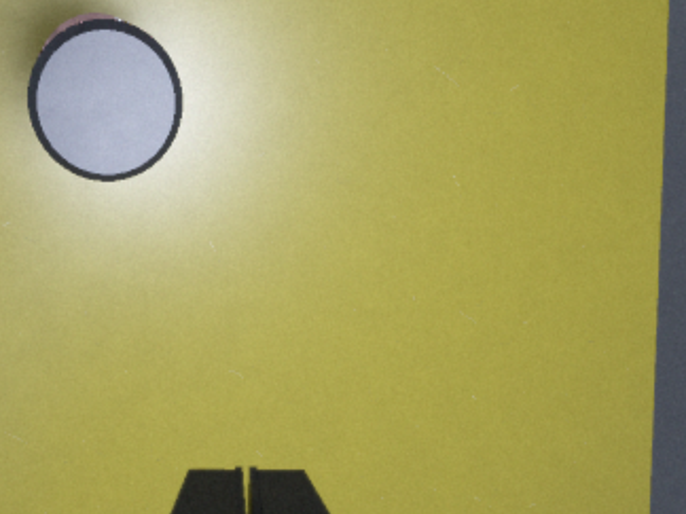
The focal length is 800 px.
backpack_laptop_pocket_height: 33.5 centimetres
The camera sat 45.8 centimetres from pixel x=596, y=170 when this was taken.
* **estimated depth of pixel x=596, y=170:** 45.8 centimetres.
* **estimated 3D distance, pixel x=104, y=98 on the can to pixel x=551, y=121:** 24.6 centimetres.
